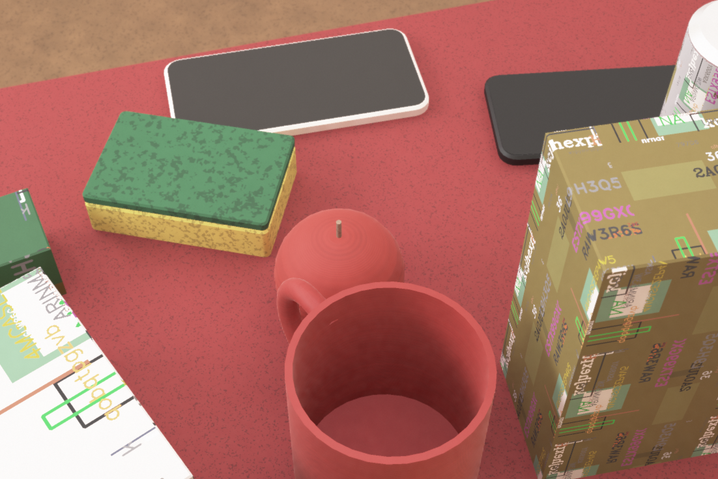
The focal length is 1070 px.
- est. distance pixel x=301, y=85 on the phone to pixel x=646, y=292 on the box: 0.31 metres.
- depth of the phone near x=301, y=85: 0.629 metres.
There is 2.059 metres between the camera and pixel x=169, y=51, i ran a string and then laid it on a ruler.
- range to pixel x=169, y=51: 2.059 metres.
